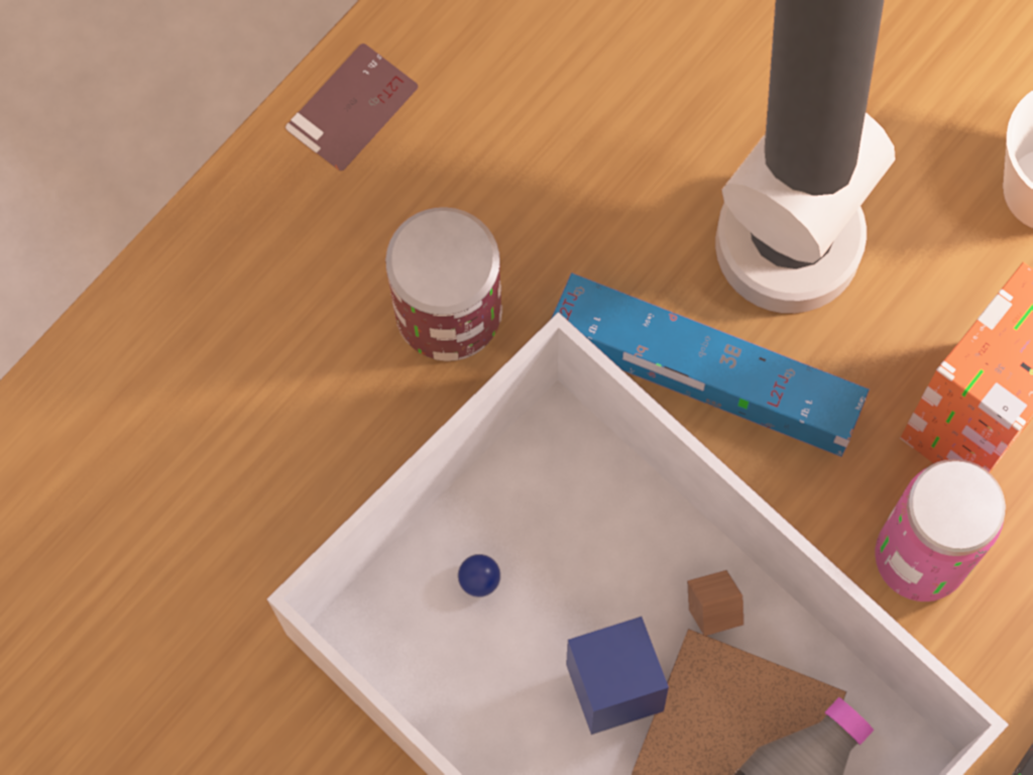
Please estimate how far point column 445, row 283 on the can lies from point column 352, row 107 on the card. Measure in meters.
Around 0.21 m.
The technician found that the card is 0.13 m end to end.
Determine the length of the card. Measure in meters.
0.13 m.
